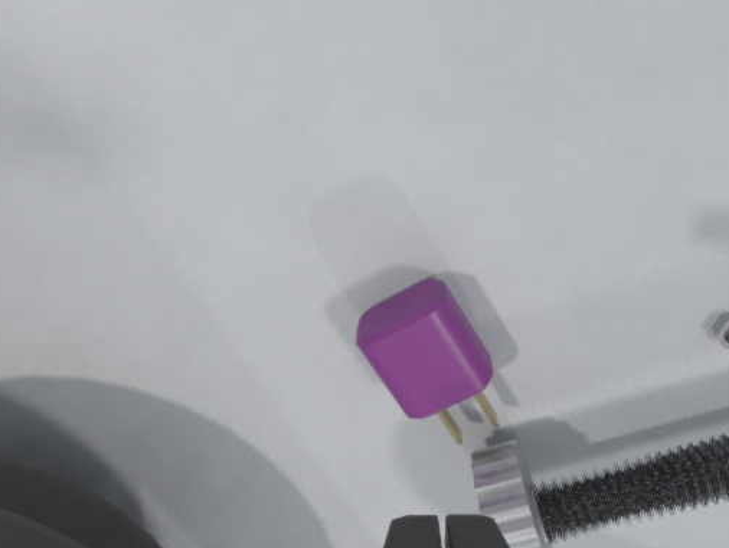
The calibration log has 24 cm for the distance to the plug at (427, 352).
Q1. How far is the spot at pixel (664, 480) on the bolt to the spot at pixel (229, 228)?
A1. 14.8 cm

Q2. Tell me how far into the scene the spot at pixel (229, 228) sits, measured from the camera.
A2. 25 cm

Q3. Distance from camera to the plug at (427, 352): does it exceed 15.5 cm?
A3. yes

